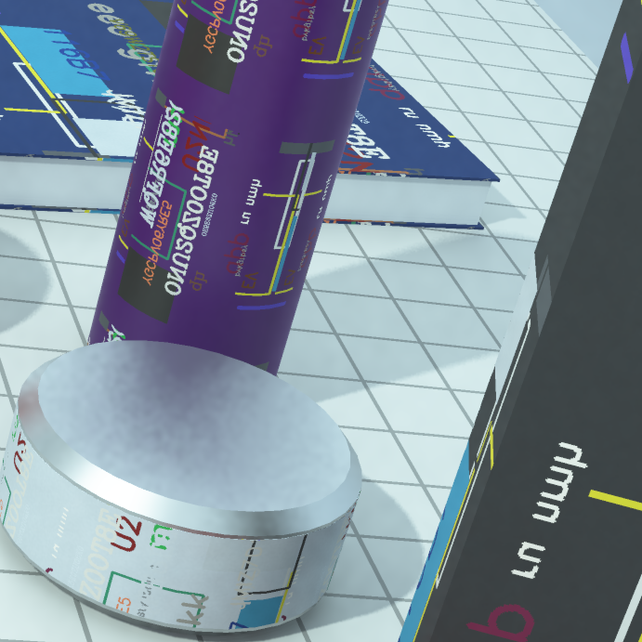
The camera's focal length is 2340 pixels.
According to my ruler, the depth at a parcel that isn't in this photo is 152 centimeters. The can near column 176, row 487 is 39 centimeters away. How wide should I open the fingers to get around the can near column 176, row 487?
Approximately 6 centimeters.
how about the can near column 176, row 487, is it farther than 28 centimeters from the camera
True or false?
True.
